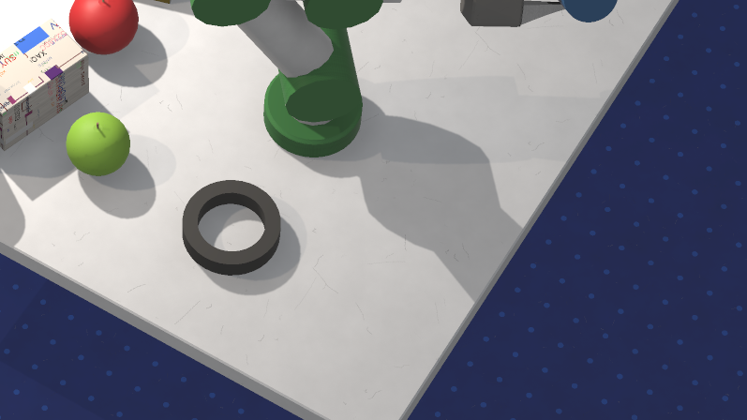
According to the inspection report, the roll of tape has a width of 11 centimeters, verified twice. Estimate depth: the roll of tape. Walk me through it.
Real span = 11.0 cm (given)
Edges: (182, 227), (280, 227)
Apparent span = 280 - 182 = 98 px
Focal length ≈ 3260 px
Depth = focal length · real span / apparent span = 3260 · 11.0 / 98 = 365.9 cm
